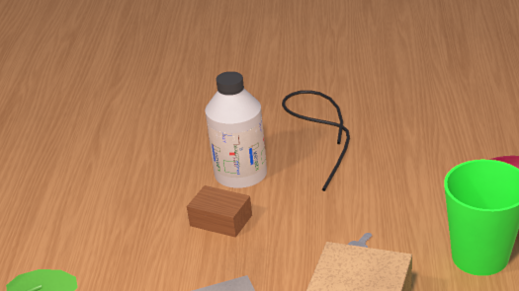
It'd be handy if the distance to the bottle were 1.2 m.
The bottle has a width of 0.06 m.
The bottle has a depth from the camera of 1.051 m.
